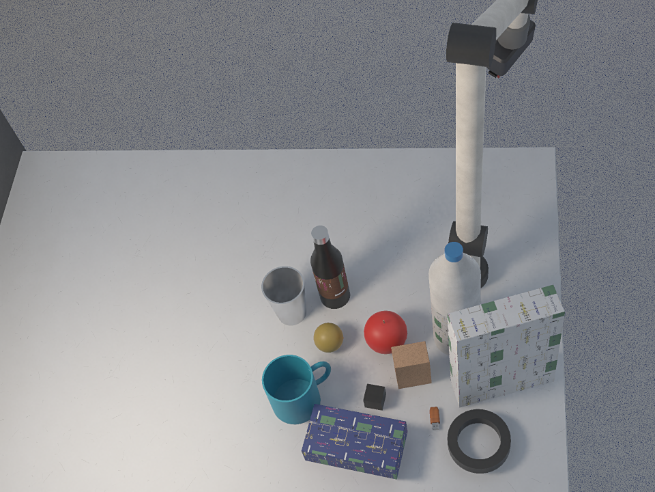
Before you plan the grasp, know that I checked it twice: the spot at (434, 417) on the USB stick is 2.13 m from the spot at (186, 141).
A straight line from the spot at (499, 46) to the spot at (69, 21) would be 2.7 m long.
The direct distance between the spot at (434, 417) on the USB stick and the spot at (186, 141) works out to 2.13 m.
